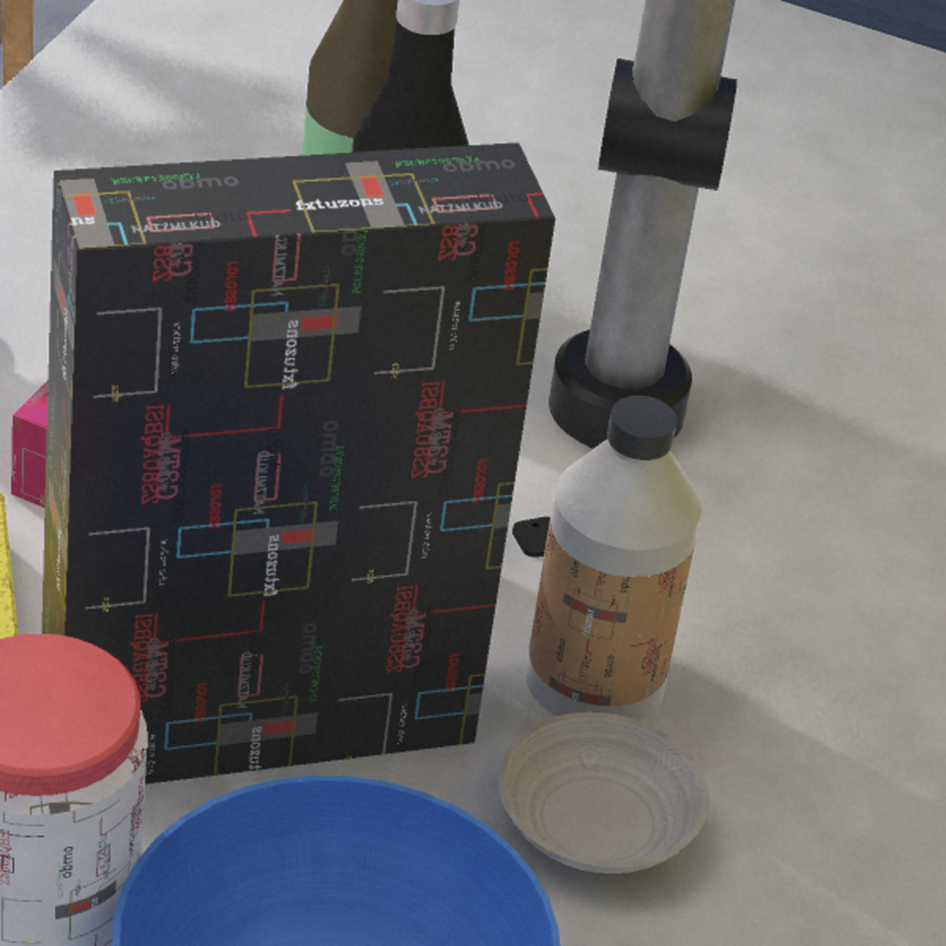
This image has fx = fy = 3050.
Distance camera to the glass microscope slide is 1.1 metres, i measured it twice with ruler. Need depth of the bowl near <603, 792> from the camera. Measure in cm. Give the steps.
Physical size ≈ 9.5 cm
Opposite edges: (500, 793), (707, 793)
Size in pixels = 707 - 500 = 207 px
Depth = focal length * physical size / size in pixels = 3050 * 9.5 / 207 = 140.0 cm
